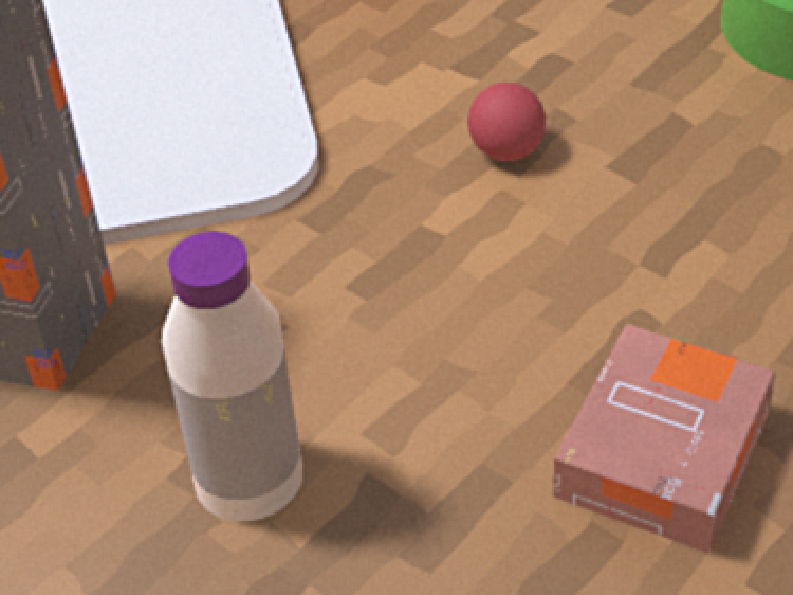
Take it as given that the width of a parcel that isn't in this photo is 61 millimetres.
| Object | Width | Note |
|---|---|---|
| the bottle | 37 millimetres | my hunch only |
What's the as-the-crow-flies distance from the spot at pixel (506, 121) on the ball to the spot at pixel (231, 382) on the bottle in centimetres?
25.5 cm or so.
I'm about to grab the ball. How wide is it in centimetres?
I'd put it at 4.1 cm.
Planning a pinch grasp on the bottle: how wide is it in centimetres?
Somewhere near 4.6 cm.
